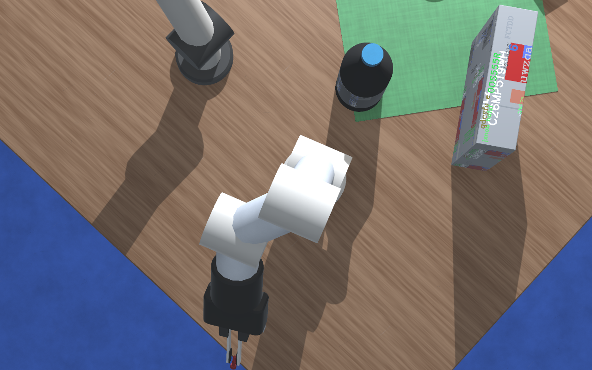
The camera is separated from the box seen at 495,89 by 211 cm.
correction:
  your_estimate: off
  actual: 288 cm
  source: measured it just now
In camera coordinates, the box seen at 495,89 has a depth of 288 cm.
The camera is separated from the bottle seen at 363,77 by 296 cm.
